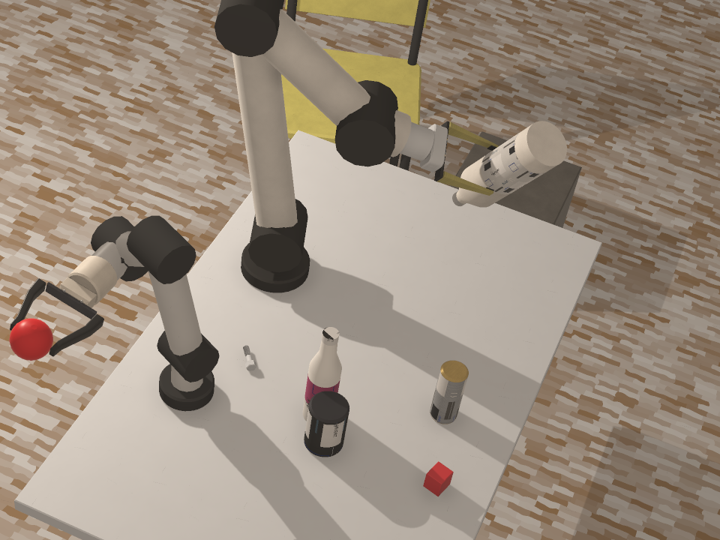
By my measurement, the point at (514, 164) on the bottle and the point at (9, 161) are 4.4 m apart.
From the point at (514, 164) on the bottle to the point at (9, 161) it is 4.4 m.
